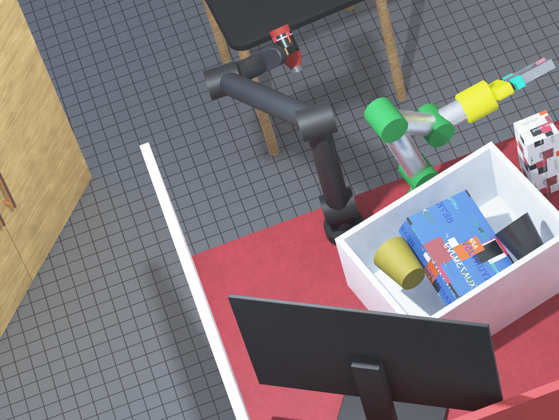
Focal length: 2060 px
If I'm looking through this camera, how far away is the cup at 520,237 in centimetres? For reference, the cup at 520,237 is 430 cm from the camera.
430 cm

